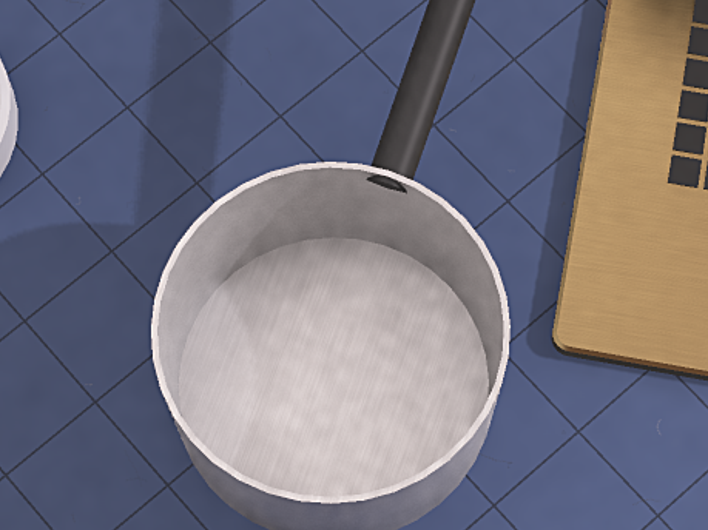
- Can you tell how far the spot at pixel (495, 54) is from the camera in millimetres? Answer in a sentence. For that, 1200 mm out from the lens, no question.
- It's 1200 mm away.
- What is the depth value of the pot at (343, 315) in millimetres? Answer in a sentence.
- That's 1146 mm.
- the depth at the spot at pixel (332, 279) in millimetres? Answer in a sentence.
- The depth is 1153 mm.
